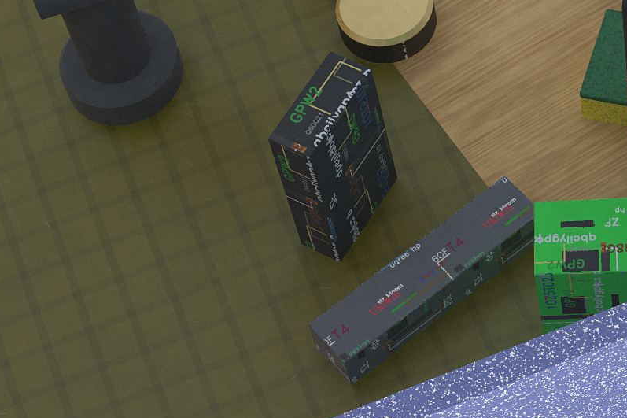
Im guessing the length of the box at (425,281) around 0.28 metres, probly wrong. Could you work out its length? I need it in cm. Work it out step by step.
Depth: about 184.9 cm
Opposite edges: (326, 357), (530, 200)
Apparent size = sqrt((530 - 326)^2 + (357 - 200)^2) = 257 px
Focal length: about 2320 px
Actual size = depth * apparent size / focal length = 184.9 * 257 / 2320 = 20.5 cm
